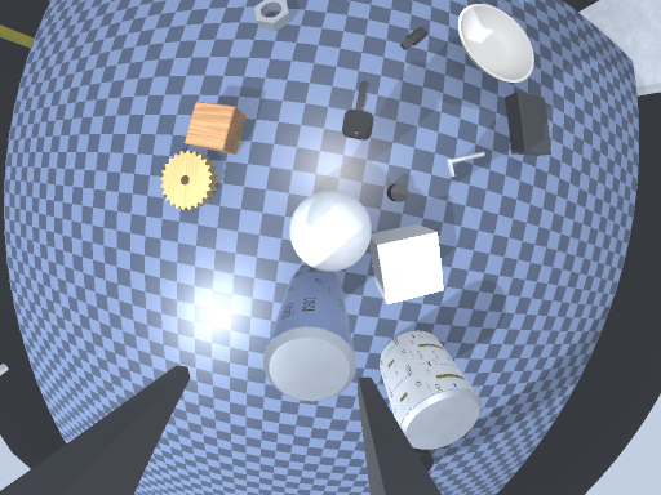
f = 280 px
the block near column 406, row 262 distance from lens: 22cm.
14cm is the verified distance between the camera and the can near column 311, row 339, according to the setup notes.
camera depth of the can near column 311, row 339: 14cm.
